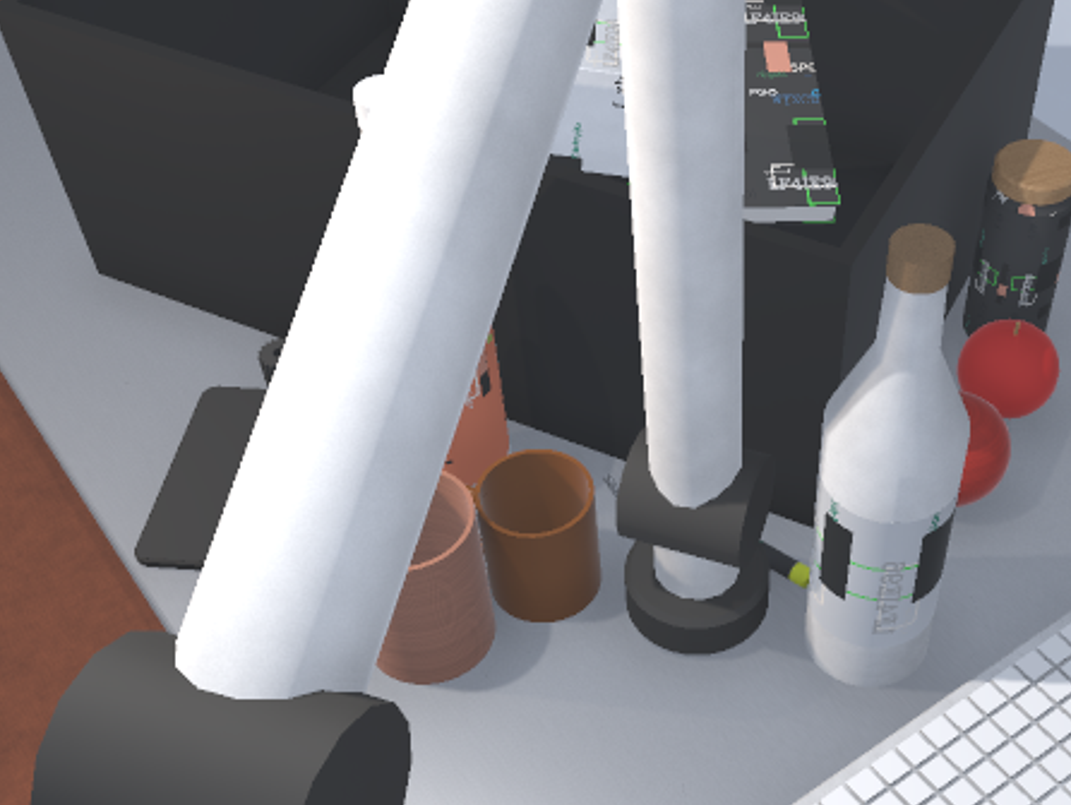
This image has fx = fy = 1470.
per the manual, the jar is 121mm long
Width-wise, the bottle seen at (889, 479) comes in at 72mm.
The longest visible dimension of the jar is 121mm.
